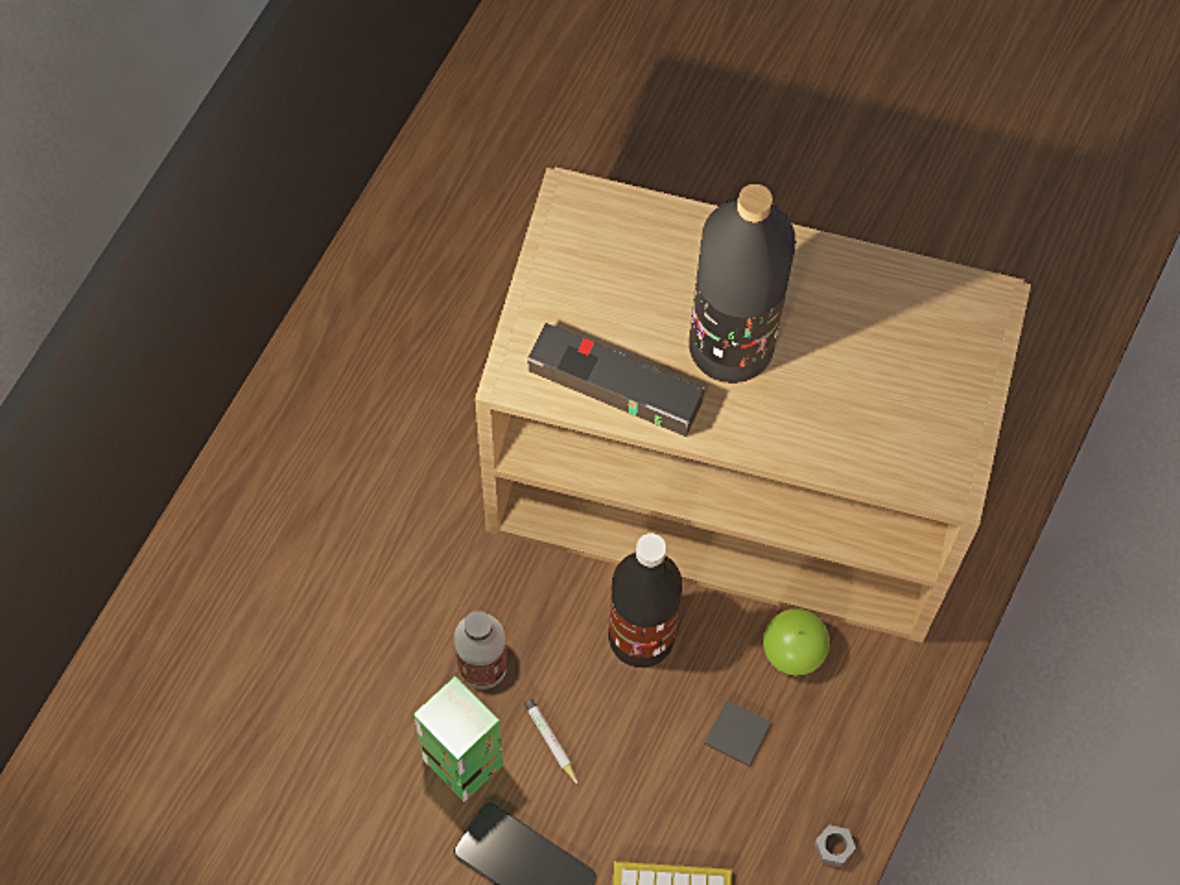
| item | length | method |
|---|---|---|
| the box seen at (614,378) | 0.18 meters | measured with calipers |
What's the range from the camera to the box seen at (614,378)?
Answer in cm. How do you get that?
Actual size = 18.0 cm (as stated)
Opposite edges: (533, 345), (696, 413)
Size in the image = √((696 − 533)² + (413 − 345)²) = 177 px
Focal length ≈ 2310 px
Depth = focal length × actual size / size in the image = 2310 × 18.0 / 177 = 234.9 cm
